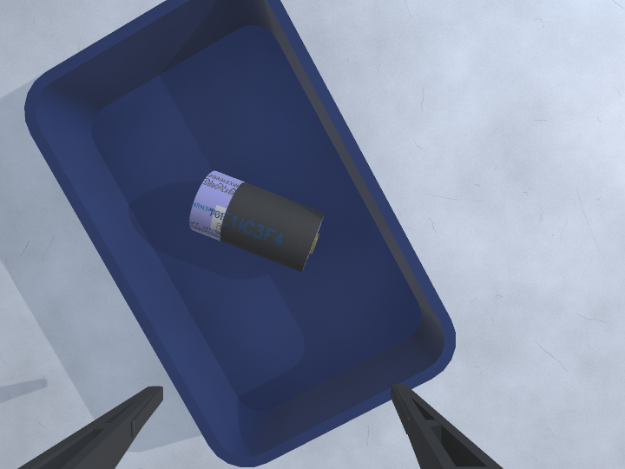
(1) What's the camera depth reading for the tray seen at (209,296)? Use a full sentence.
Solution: The camera depth at the tray seen at (209,296) is 22.1 centimeters.
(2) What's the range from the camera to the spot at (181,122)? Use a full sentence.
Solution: The distance between the lens and the spot at (181,122) is 21.6 centimeters.
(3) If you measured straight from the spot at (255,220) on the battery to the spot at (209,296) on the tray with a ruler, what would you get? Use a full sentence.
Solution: A straight line from the spot at (255,220) on the battery to the spot at (209,296) on the tray would be 6.4 centimeters long.
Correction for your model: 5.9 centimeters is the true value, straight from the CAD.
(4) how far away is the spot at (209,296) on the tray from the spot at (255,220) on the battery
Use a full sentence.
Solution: The distance from the spot at (255,220) on the battery to the spot at (209,296) on the tray is 5.9 centimeters.
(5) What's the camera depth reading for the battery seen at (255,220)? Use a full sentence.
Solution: The distance between the lens and the battery seen at (255,220) is 17 centimeters.
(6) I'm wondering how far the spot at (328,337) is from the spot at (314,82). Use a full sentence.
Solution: Between the spot at (314,82) and the spot at (328,337), the distance is 12.4 centimeters.
